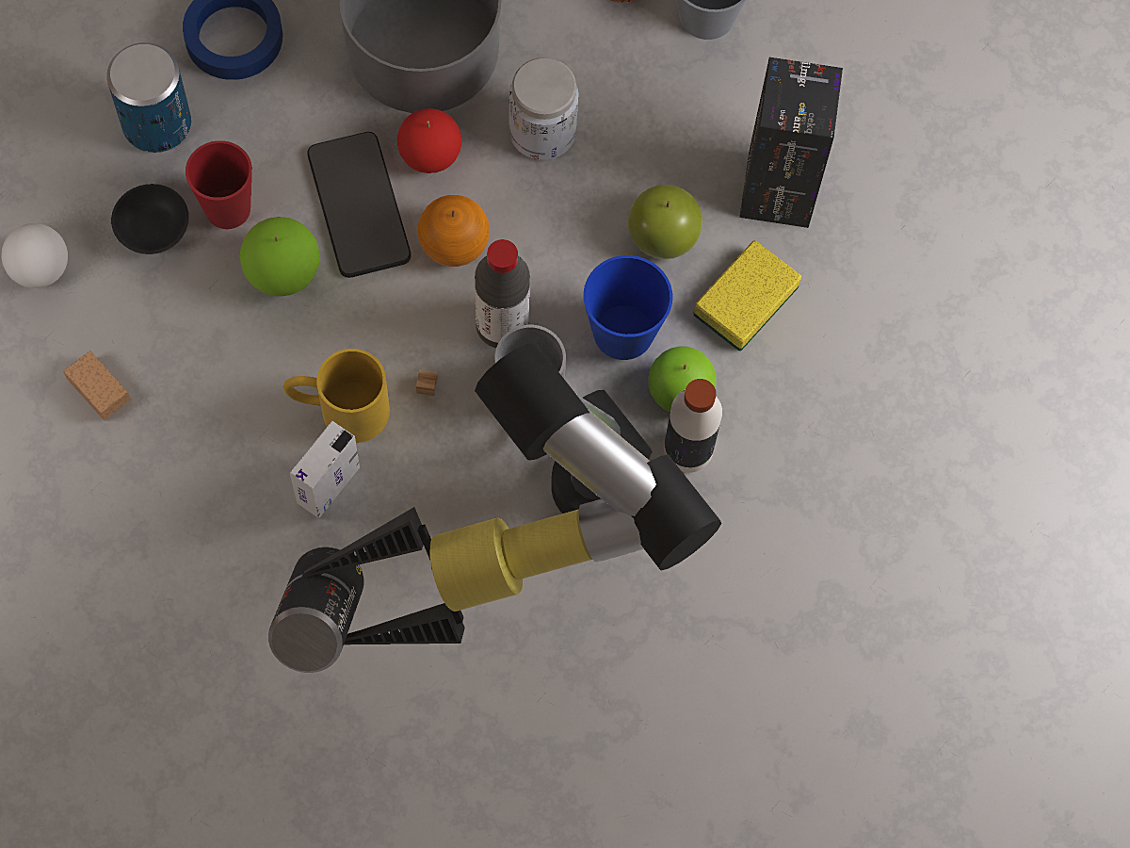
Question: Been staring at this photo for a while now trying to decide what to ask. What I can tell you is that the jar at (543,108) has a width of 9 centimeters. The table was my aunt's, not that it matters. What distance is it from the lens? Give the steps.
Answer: True span ≈ 9.0 cm (your figure)
Edges: (510, 107), (577, 109)
Apparent span = √((577 − 510)² + (109 − 107)²) = 67 px
Focal length ≈ 2330 px
Distance from the camera = focal length × true span ÷ apparent span = 2330 × 9.0 ÷ 67 = 313.0 cm
